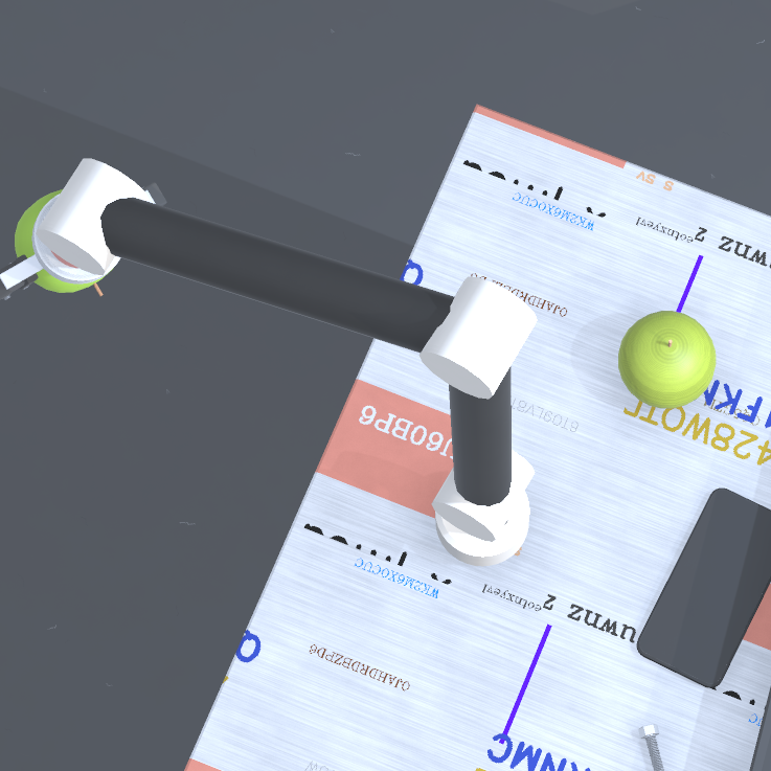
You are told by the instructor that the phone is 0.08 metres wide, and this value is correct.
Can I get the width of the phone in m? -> 0.08 meters.
